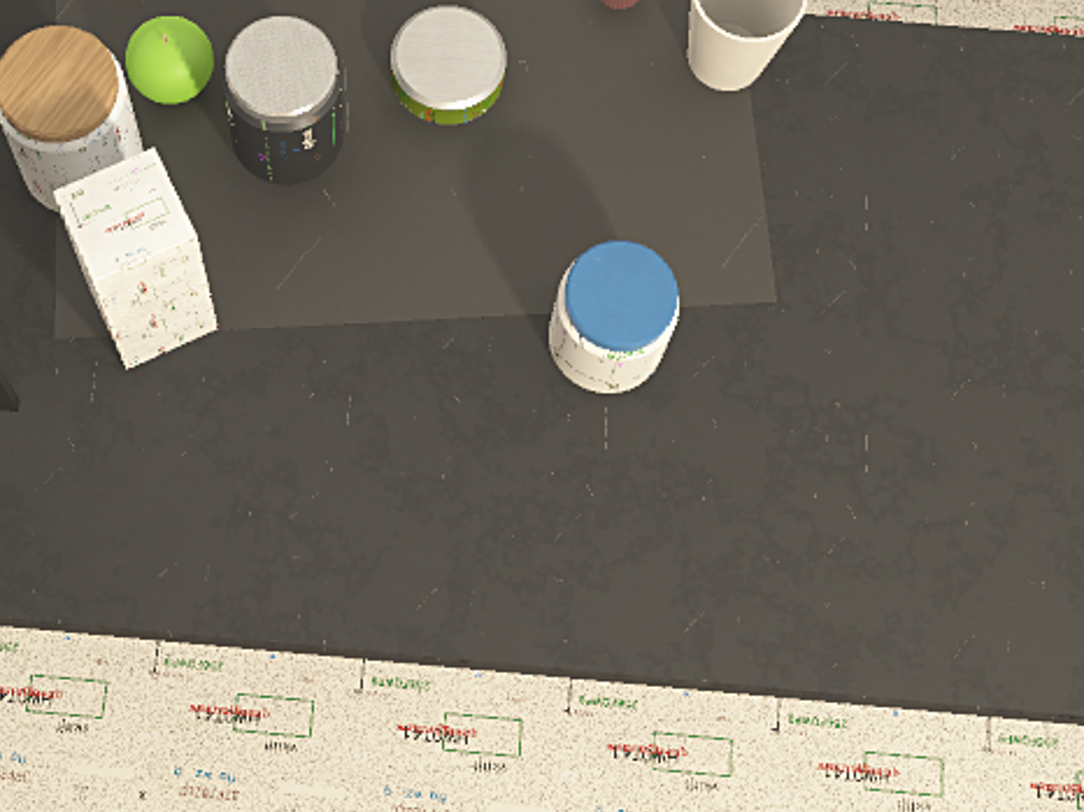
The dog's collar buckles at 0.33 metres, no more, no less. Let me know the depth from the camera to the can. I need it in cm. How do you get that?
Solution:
True span ≈ 8.2 cm
Opposite edges: (391, 65), (503, 65)
Span in the image = 503 - 391 = 112 px
Focal length ≈ 2050 px
Depth = focal length · true span / span in the image = 2050 · 8.2 / 112 = 150.1 cm
